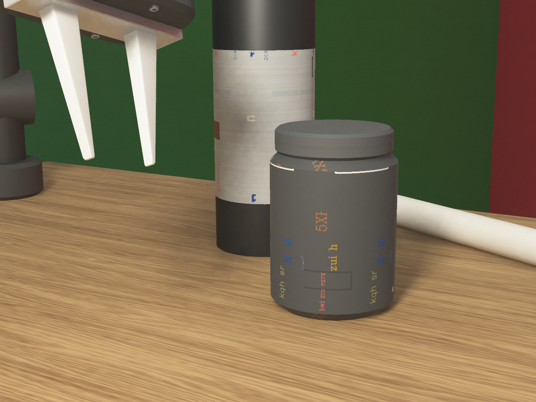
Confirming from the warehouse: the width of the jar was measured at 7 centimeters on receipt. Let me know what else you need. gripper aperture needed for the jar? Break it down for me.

Physical size = 7.0 cm (as stated)
So the width is 7.0 cm.
